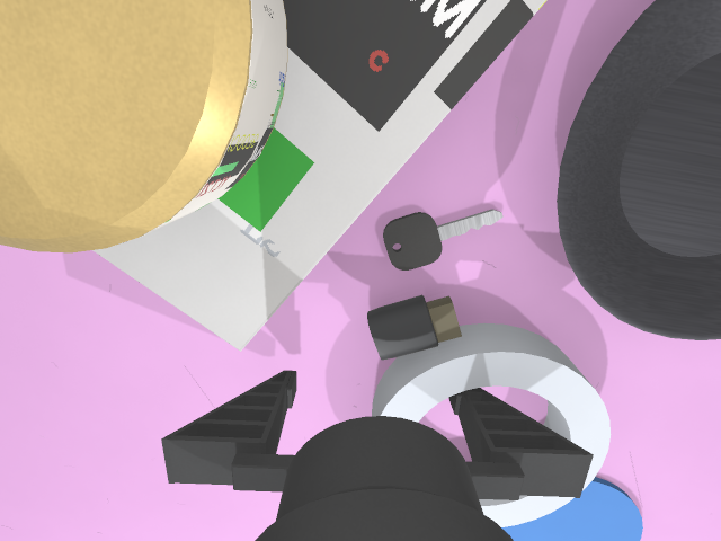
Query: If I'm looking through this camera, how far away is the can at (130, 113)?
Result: approximately 6cm
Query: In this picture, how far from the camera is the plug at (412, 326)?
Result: approximately 16cm
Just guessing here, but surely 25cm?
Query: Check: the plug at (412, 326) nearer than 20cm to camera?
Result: yep
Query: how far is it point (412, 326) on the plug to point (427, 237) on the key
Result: approximately 4cm
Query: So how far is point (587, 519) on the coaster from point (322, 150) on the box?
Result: approximately 26cm
